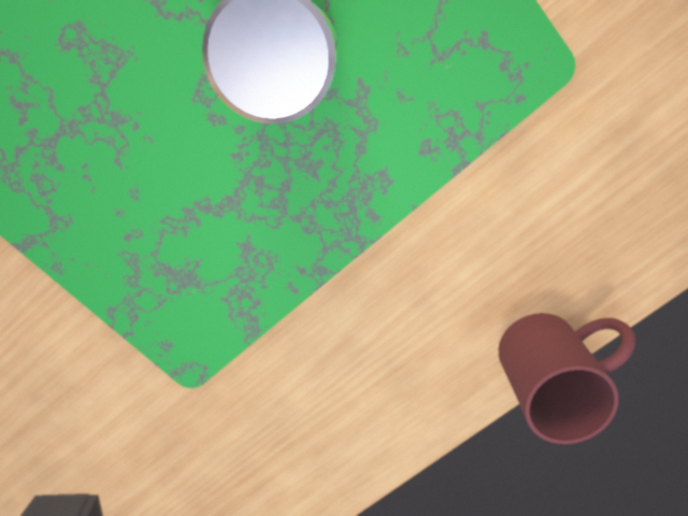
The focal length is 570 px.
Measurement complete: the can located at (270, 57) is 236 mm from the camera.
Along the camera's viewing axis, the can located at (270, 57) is 236 mm out.
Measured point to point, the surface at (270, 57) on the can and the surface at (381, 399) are 249 mm apart.
